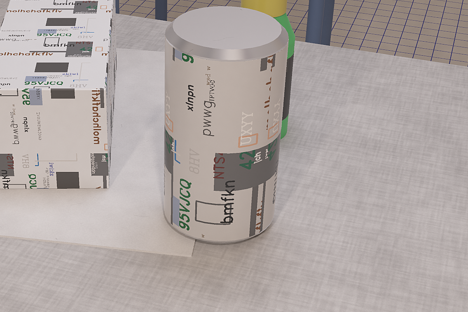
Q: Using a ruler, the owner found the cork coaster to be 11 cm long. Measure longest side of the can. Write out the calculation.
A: Distance from the camera ≈ 50.7 cm
Edge pixels: (225, 243), (227, 6)
Apparent span = √((227 − 225)² + (243 − 6)²) = 237 px
Focal length ≈ 900 px
Actual span = distance from the camera × apparent span ÷ focal length = 50.7 × 237 ÷ 900 = 13.4 cm
